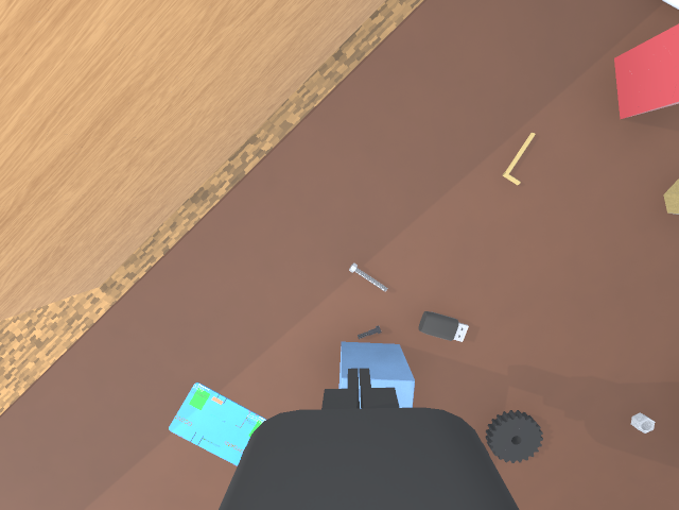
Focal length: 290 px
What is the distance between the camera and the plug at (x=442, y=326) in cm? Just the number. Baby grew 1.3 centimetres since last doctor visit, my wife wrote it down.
23
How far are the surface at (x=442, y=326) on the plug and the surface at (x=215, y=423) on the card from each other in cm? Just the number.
21
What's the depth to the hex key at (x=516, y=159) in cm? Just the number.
21.5
